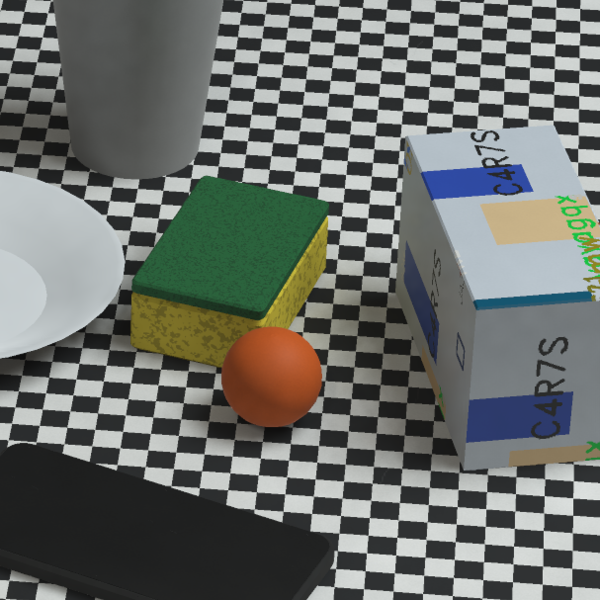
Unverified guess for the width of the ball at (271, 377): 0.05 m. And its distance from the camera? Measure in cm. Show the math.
Actual span ≈ 3.9 cm
Opposite edges: (221, 376), (321, 376)
Span in the image = 321 - 221 = 100 px
Focal length ≈ 4090 px
Distance = focal length * actual span / span in the image = 4090 * 3.9 / 100 = 159.5 cm
